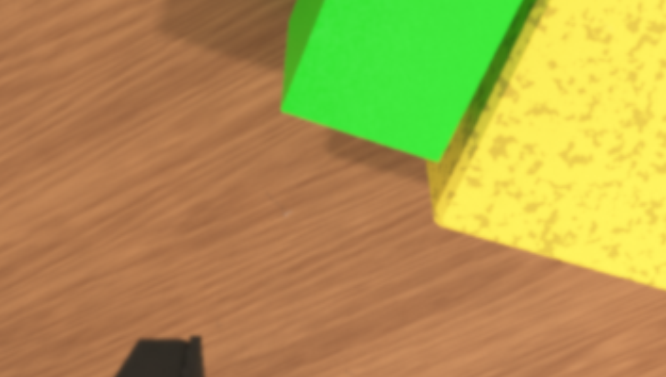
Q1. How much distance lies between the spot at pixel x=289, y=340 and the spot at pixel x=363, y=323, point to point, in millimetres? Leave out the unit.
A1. 24

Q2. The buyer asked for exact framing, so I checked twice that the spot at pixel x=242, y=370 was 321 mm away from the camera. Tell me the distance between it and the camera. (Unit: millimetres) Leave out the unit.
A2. 321

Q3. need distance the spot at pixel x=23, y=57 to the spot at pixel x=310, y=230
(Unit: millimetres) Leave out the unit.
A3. 91

